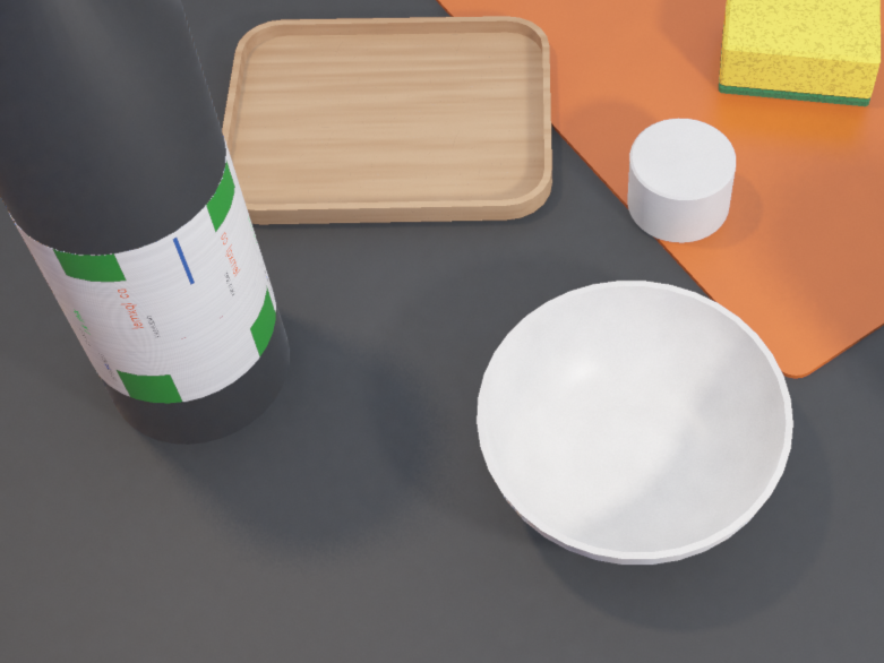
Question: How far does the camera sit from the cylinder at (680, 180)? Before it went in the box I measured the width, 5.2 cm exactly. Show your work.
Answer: Physical size ≈ 5.2 cm (from the question)
Endpoints: (629, 177), (732, 183)
Apparent size = √((732 - 629)² + (183 - 177)²) = 103 px
Focal length ≈ 1360 px
Depth = focal length · physical size / apparent size = 1360 · 5.2 / 103 = 68.7 cm
